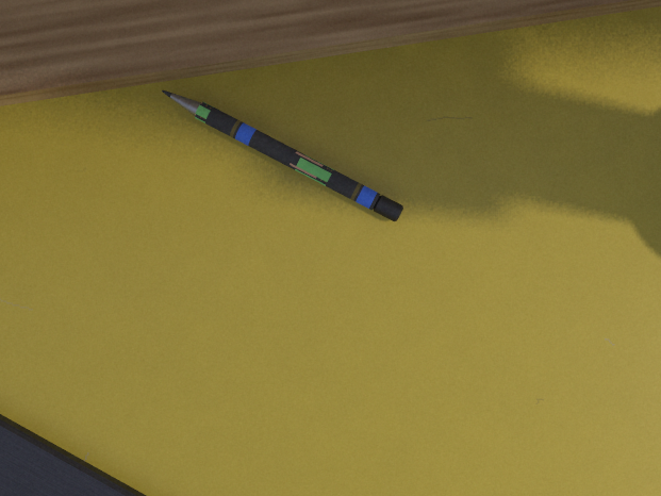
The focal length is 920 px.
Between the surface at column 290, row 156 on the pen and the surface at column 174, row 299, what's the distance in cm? 8.7
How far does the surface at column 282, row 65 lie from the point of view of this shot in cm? 43.9
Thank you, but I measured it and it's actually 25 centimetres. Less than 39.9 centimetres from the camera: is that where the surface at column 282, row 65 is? Yes
